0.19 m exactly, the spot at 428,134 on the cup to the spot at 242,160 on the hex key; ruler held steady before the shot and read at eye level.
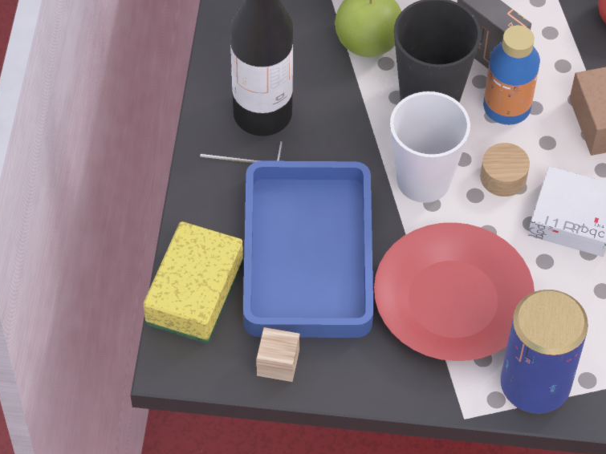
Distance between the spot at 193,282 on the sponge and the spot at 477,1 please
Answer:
0.42 m.
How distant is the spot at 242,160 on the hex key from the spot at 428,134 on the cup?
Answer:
0.19 m.
